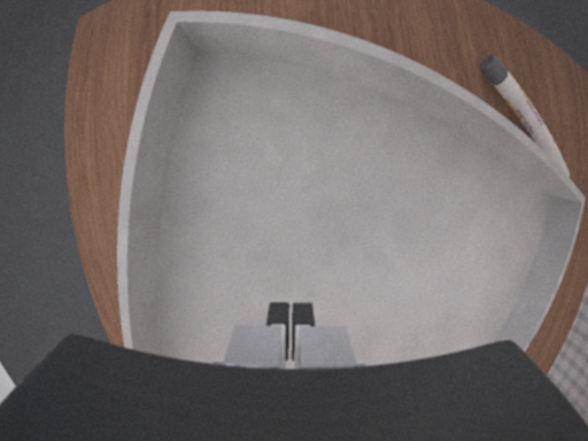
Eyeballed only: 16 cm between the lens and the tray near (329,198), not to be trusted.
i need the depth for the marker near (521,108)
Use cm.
About 10.8 cm.
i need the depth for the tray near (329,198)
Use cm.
About 12.7 cm.
